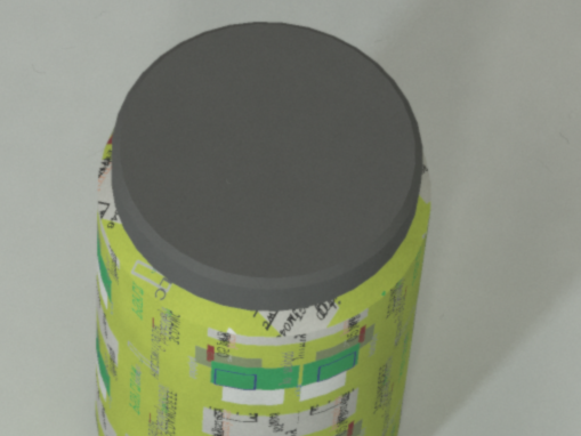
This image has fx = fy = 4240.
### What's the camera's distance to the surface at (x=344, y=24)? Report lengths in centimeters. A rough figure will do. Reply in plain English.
The distance between the lens and the surface at (x=344, y=24) is 122 centimetres.

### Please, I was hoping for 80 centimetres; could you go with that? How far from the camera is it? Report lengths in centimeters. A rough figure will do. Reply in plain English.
In camera coordinates, the surface at (x=344, y=24) has a depth of 122 centimetres.

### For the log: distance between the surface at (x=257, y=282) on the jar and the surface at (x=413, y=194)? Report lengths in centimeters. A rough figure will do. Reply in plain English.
The 3D distance between the surface at (x=257, y=282) on the jar and the surface at (x=413, y=194) comes to 5 centimetres.

